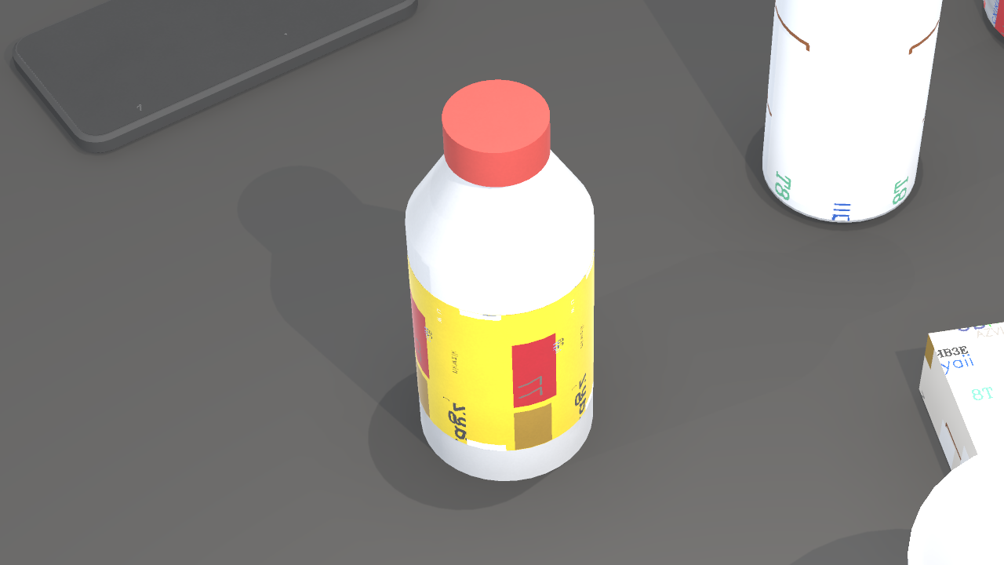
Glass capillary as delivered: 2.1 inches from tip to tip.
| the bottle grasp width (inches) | 2 |
